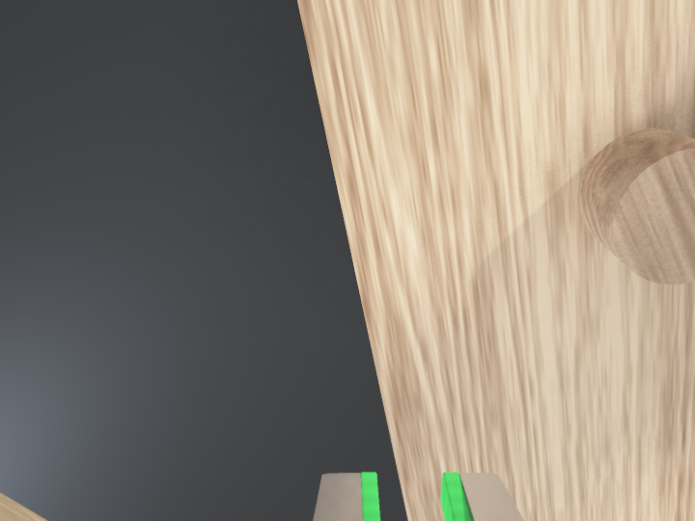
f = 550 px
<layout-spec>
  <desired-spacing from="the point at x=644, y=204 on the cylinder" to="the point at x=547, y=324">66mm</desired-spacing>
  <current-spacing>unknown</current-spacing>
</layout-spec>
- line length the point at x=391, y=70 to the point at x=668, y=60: 73mm
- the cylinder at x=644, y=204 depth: 136mm
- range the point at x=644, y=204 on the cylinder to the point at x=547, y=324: 56mm
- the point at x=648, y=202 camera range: 135mm
